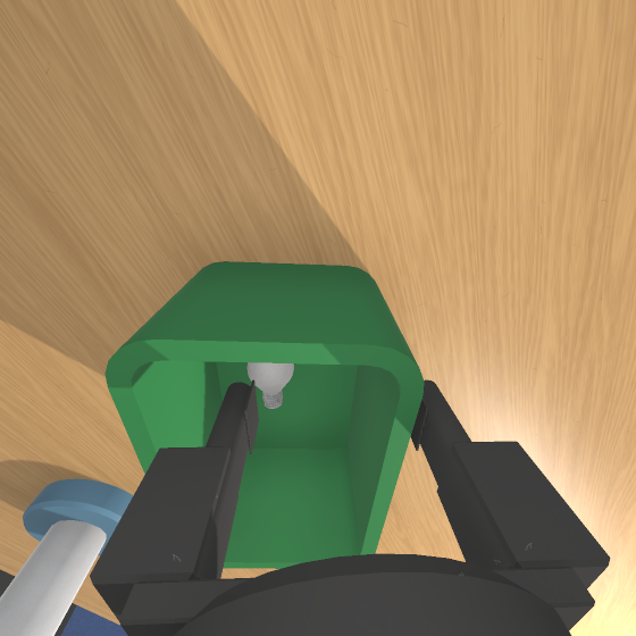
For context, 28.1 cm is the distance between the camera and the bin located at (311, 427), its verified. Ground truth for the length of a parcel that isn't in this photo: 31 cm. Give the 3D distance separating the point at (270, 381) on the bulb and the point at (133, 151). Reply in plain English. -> The 3D distance between the point at (270, 381) on the bulb and the point at (133, 151) comes to 16.7 cm.
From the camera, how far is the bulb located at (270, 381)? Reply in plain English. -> Measured from the camera, the bulb located at (270, 381) is 20.4 cm away.
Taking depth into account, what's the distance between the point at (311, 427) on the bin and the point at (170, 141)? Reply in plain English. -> A straight line from the point at (311, 427) on the bin to the point at (170, 141) would be 25.5 cm long.
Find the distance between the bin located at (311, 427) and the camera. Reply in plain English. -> The z-distance from the camera to the bin located at (311, 427) is 28.1 cm.
